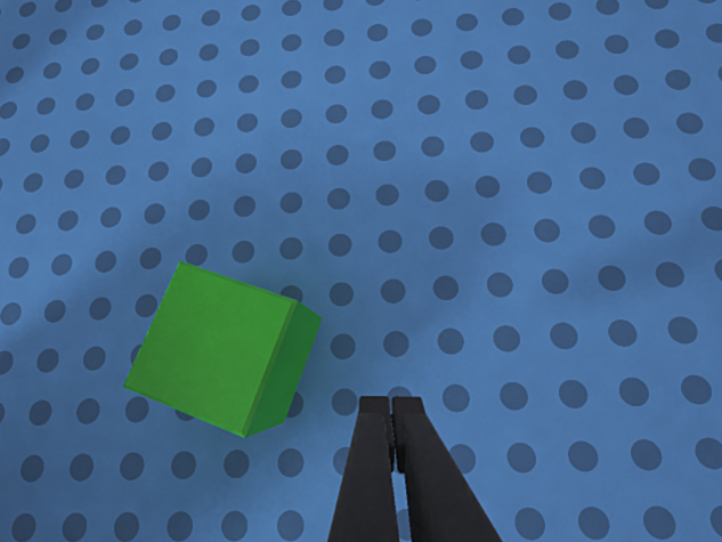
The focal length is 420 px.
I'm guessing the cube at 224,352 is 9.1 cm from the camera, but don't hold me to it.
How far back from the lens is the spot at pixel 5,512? 14.2 cm.
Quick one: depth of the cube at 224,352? 11 cm.
